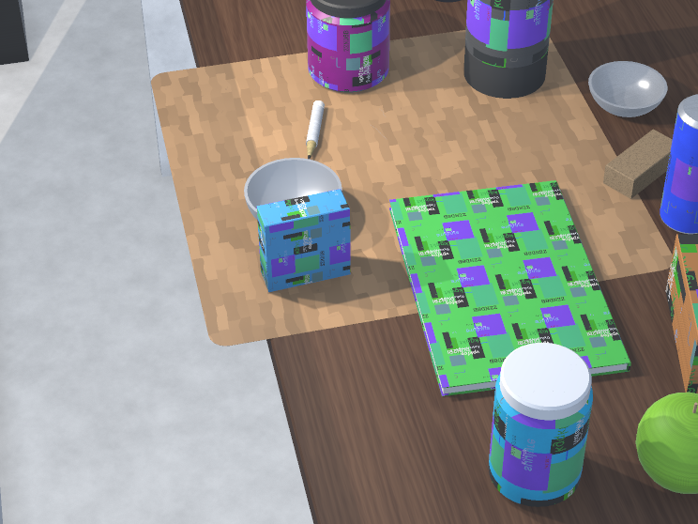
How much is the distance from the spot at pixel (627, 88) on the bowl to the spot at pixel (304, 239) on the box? 44.4 cm
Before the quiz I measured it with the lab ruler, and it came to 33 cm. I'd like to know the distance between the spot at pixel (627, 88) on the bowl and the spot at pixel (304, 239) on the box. 33 cm
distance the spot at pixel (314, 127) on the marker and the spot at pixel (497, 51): 15.2 cm
